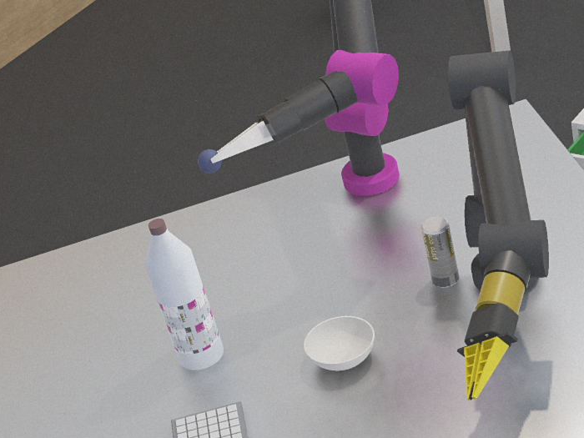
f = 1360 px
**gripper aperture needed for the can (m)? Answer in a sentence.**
I'd put it at 0.05 m.

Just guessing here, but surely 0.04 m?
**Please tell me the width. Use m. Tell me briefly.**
Somewhere near 0.05 m.

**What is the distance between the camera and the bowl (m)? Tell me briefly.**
Roughly 2.51 m from the viewpoint.

